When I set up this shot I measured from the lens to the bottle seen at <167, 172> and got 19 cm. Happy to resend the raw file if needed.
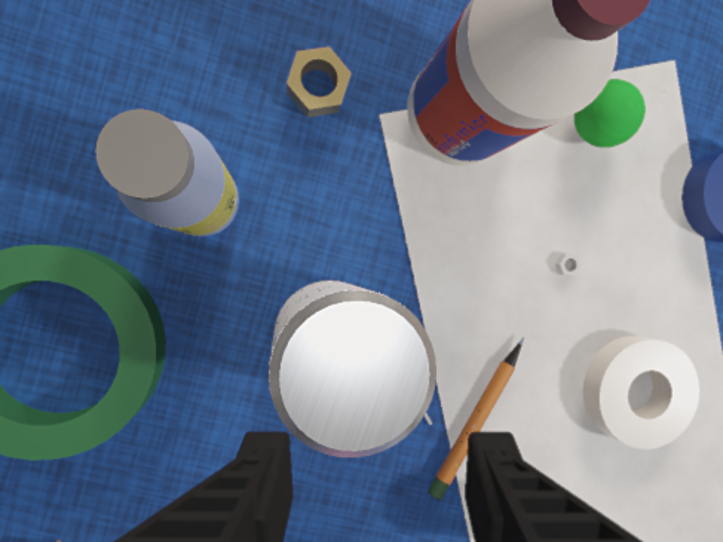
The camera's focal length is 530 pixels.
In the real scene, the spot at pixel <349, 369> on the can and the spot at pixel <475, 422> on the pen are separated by 16 cm, point to point.
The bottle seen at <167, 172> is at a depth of 19 cm.
